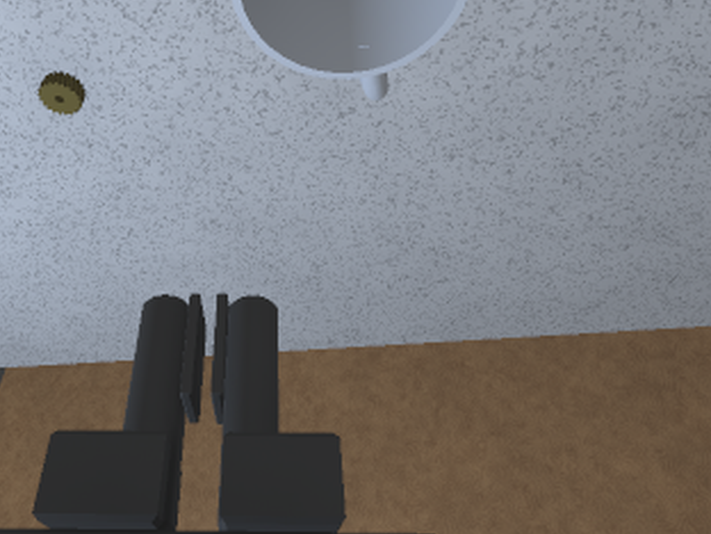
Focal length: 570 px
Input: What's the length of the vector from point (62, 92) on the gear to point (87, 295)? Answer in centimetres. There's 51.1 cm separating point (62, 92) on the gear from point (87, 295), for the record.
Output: 51.1cm
